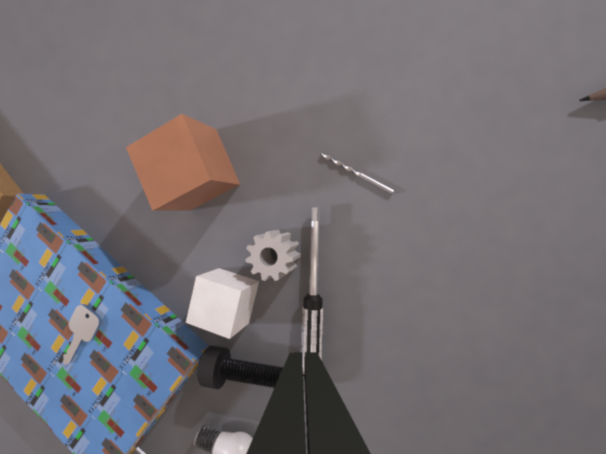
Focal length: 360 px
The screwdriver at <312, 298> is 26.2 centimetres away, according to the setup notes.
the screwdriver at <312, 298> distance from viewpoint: 26.2 centimetres
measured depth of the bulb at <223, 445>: 27.5 centimetres
